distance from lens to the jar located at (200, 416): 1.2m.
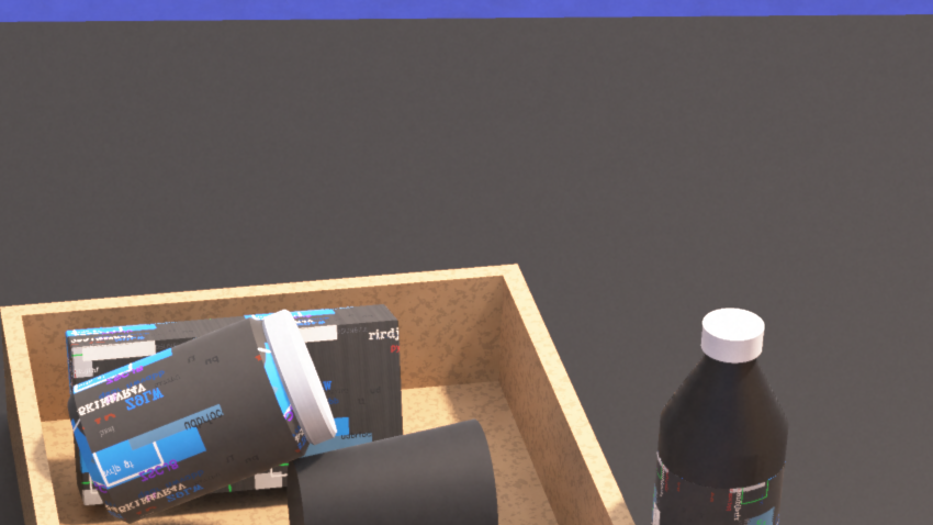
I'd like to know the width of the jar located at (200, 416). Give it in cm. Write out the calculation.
Distance from the camera = 120.0 cm (as stated)
Endpoints: (172, 347), (227, 485)
Apparent size = sqrt((227 - 172)^2 + (485 - 347)^2) = 149 px
Focal length ≈ 3050 px
True size = distance from the camera * apparent size / focal length = 120.0 * 149 / 3050 = 5.9 cm
